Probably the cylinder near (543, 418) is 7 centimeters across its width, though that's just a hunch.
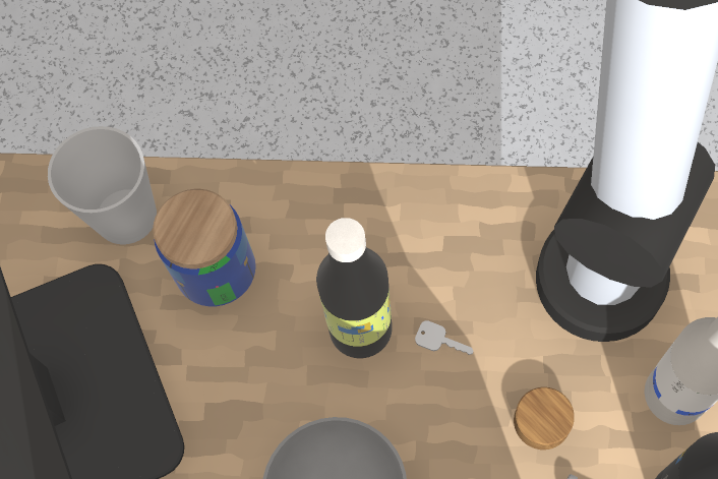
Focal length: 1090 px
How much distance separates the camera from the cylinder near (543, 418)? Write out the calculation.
Physical span ≈ 5.4 cm
Opposite edges: (514, 418), (574, 418)
Span in the image = 574 - 514 = 60 px
Depth = focal length · physical span / span in the image = 1090 · 5.4 / 60 = 98.1 cm
